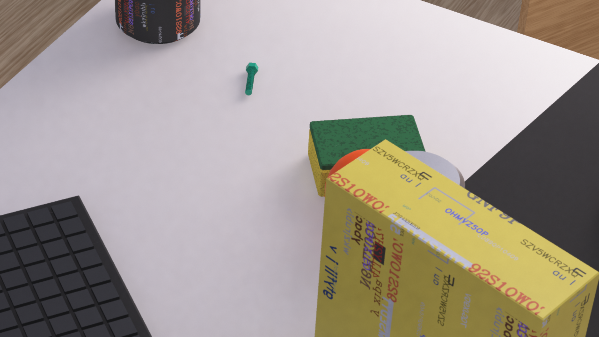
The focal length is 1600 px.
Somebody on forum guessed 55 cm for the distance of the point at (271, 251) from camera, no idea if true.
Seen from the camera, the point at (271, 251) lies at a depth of 123 cm.
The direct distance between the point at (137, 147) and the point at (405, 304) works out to 40 cm.
